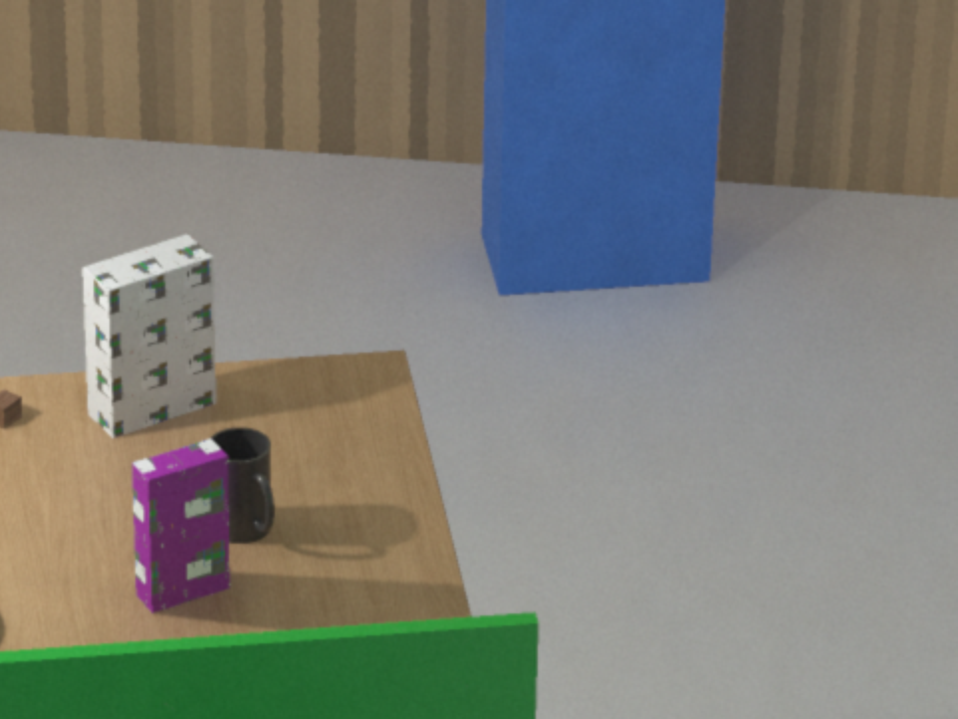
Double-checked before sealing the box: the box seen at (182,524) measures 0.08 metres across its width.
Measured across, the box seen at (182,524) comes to 0.08 metres.
